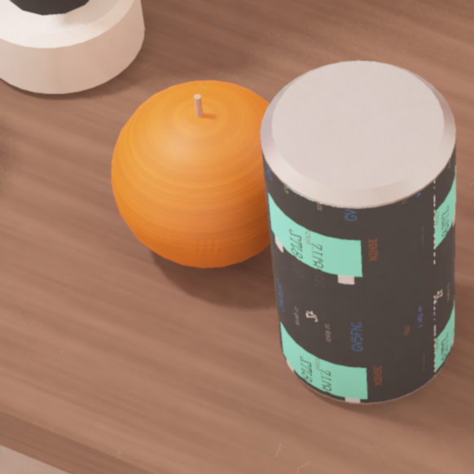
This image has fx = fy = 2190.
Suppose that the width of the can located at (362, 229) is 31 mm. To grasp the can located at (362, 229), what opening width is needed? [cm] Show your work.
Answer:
Real span = 3.1 cm (from the question)
There's nothing to calculate: the width is 3.1 cm.
